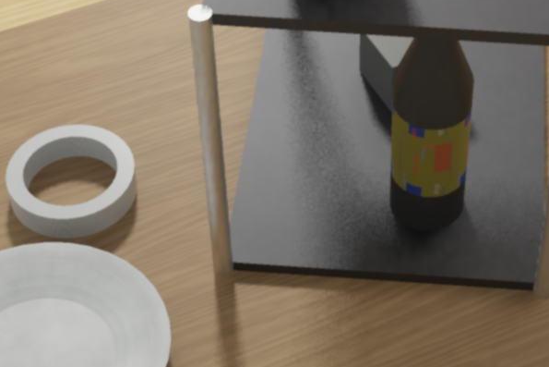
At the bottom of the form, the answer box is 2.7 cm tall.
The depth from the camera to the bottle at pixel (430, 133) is 111 cm.
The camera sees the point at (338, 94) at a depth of 130 cm.
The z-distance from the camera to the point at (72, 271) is 118 cm.
